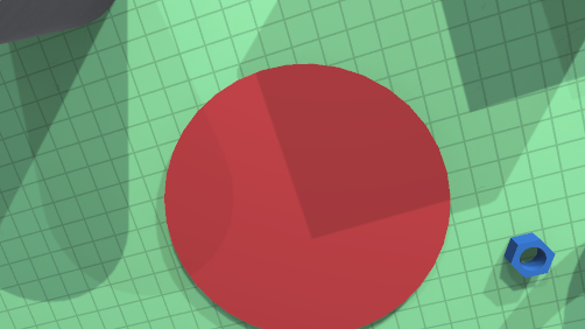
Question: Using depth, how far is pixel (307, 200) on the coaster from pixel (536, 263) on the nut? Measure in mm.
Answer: 84

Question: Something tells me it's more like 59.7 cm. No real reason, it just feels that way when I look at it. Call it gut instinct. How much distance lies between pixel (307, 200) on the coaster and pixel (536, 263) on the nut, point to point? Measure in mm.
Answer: 84

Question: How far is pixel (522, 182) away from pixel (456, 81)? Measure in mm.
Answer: 43

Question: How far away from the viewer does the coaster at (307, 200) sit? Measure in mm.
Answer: 173

